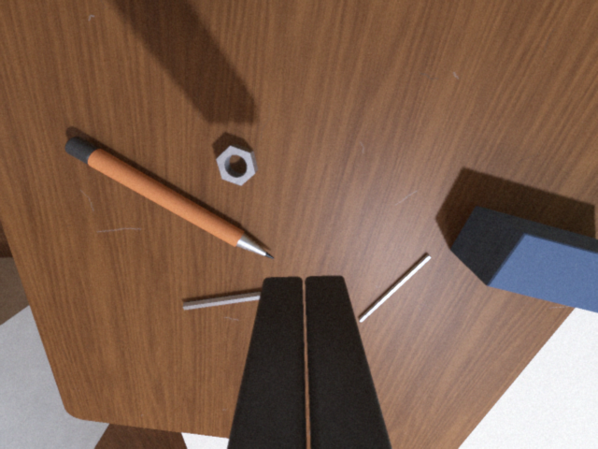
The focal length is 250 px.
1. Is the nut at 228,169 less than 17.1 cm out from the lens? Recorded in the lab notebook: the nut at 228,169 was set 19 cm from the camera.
No
